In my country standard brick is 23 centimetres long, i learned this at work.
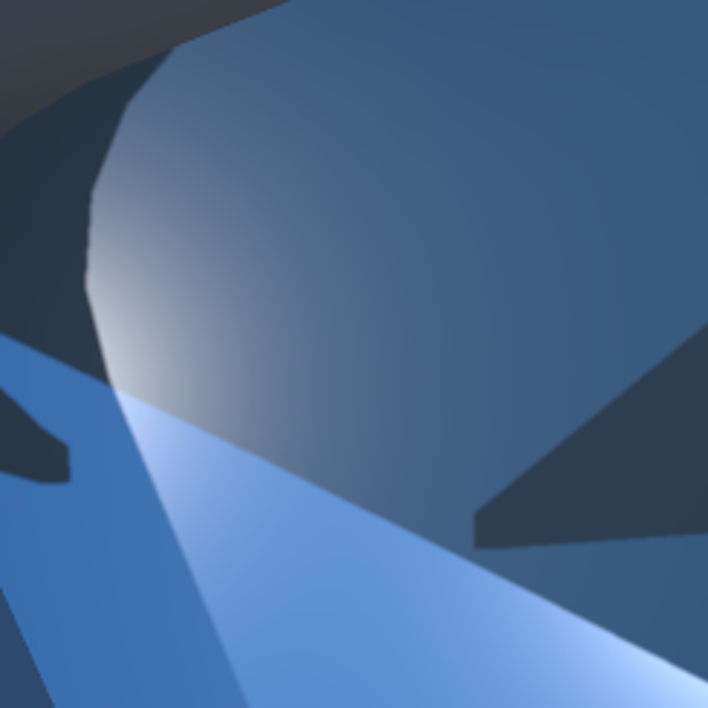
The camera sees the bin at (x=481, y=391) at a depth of 19 centimetres.
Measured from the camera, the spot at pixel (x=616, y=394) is 18 centimetres away.
